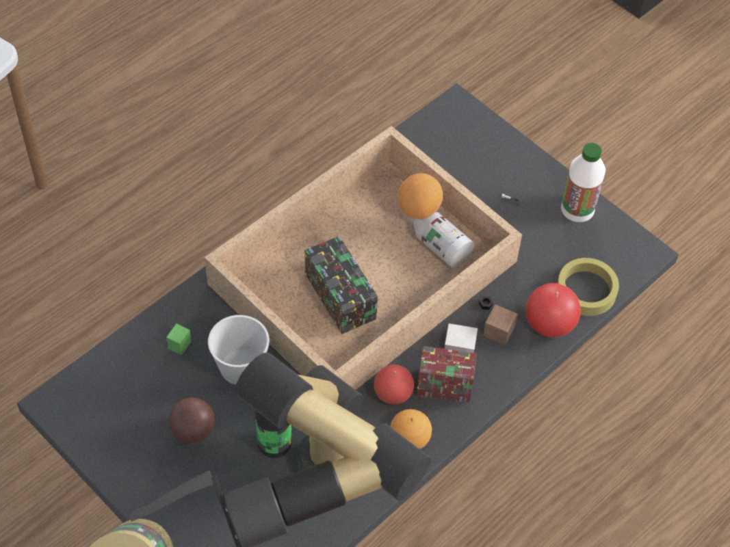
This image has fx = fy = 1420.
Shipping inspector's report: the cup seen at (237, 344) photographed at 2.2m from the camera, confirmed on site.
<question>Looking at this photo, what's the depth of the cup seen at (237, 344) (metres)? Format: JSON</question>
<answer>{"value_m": 2.2}</answer>
